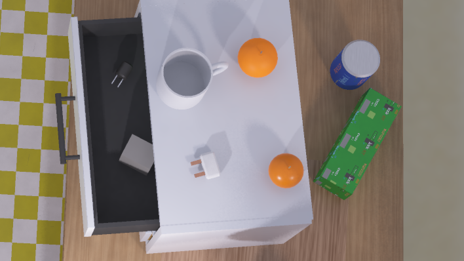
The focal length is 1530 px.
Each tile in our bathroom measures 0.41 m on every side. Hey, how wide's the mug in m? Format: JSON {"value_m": 0.09}
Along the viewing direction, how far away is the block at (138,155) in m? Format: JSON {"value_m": 2.71}
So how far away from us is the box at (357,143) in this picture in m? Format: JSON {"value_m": 2.89}
